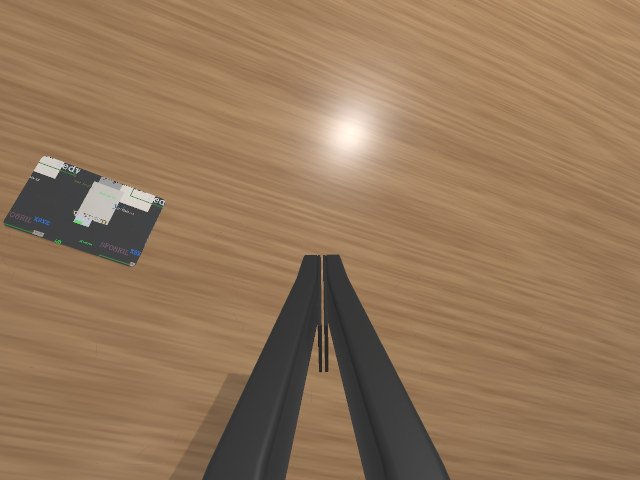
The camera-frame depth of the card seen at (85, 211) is 0.178 metres.
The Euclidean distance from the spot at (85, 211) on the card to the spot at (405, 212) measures 0.249 metres.
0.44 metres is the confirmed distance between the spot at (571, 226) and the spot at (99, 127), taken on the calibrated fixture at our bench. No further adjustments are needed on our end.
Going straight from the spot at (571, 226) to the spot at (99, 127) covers 0.44 metres.
